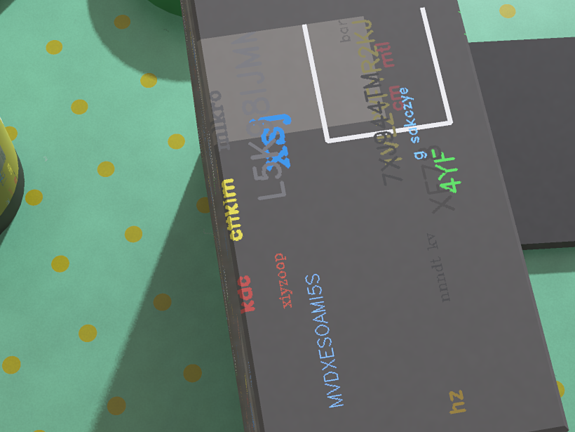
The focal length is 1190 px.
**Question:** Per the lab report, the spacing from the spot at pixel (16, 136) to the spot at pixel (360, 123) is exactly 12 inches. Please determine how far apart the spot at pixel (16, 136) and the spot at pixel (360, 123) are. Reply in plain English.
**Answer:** The segment joining the spot at pixel (16, 136) and the spot at pixel (360, 123) has a length of 12 inches.

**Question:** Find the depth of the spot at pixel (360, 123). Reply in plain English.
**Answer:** The camera depth at the spot at pixel (360, 123) is 7.9 inches.

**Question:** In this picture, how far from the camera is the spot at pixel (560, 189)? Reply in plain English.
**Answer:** The spot at pixel (560, 189) has a depth from the camera of 18.4 inches.

